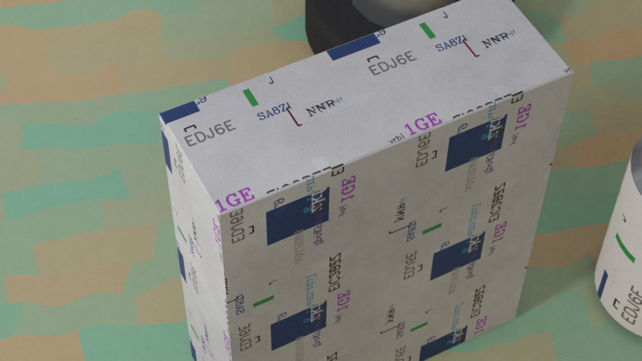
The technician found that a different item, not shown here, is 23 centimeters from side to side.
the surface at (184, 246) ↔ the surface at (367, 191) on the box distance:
10.1 centimeters
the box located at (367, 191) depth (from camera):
54.3 centimeters
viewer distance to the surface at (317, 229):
54.6 centimeters
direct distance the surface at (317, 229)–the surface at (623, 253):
19.9 centimeters
